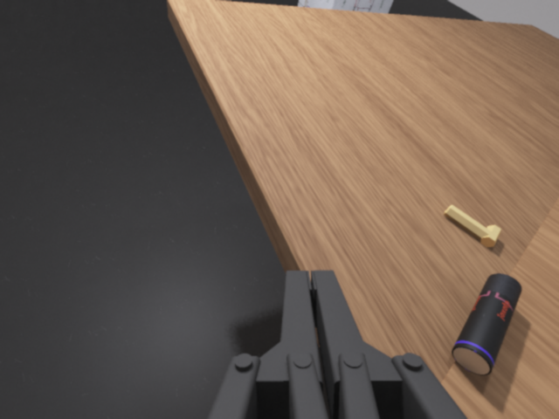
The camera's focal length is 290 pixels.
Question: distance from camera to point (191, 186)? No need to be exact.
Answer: 1.25 meters

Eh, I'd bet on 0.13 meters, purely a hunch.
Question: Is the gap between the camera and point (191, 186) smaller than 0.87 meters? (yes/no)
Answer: no

